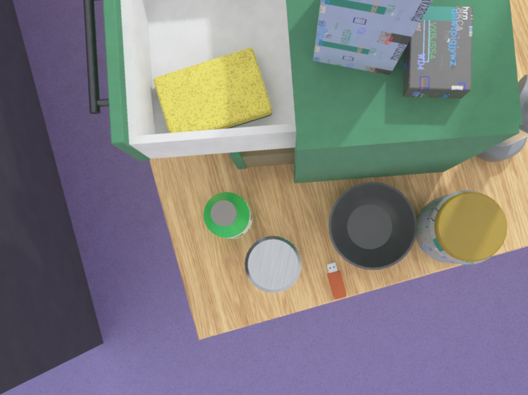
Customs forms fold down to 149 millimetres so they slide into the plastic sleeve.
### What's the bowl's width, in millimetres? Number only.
113

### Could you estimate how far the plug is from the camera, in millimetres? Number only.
890

